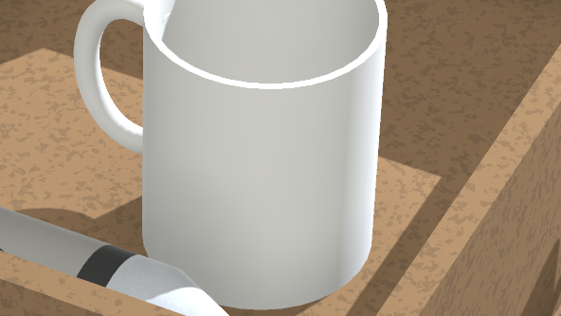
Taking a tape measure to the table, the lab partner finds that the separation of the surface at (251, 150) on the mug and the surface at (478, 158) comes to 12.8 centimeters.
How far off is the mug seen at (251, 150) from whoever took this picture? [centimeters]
89.7 centimeters.

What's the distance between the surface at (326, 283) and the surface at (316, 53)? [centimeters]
I get 7.5 centimeters.

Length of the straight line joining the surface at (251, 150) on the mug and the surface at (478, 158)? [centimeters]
Based on your figure, 12.8 centimeters.

